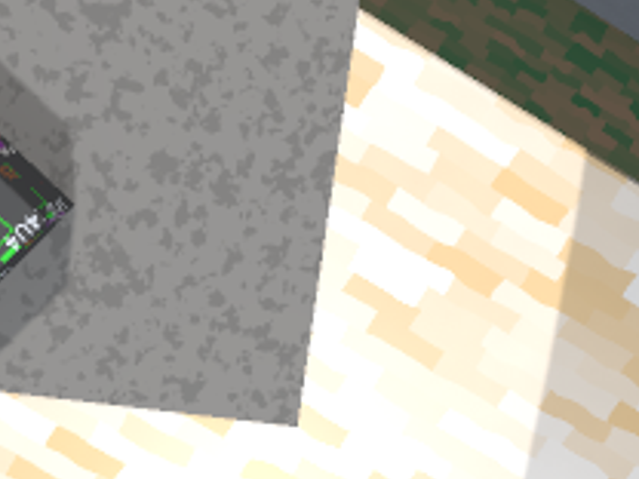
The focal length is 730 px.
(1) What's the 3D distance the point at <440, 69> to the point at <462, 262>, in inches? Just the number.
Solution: 3.6
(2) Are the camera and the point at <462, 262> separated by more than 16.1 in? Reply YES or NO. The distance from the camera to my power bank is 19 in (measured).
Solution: NO
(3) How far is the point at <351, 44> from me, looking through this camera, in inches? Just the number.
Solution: 12.7
